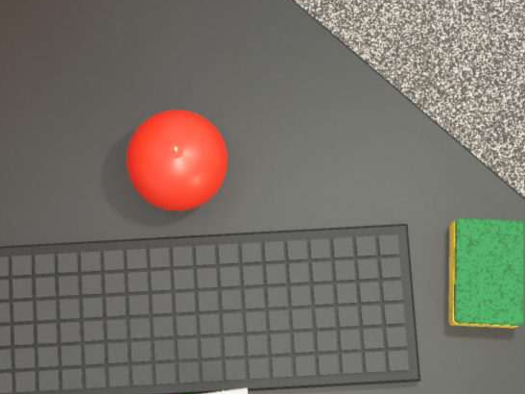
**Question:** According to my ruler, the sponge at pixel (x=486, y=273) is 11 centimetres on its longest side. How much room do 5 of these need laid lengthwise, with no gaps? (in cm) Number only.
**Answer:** 55

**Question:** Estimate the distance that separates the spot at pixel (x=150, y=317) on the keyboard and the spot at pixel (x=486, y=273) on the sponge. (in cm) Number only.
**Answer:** 35

